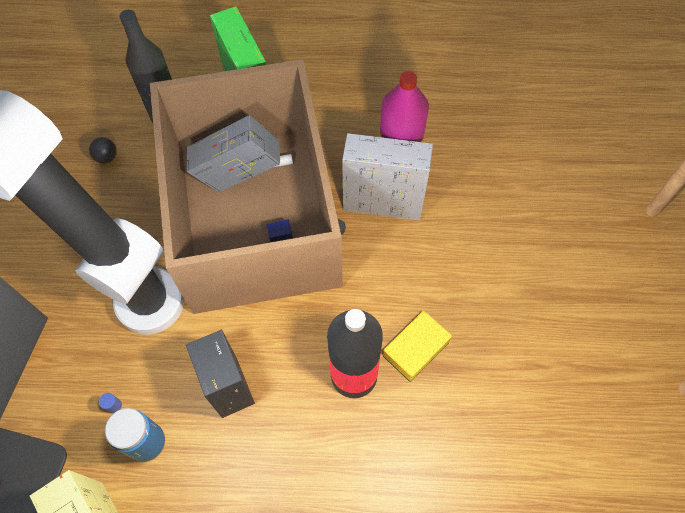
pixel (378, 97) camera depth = 1.553 m.
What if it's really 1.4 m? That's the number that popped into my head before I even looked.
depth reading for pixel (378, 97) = 1.553 m.
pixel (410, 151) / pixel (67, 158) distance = 0.772 m.
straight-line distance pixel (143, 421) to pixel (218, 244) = 0.416 m.
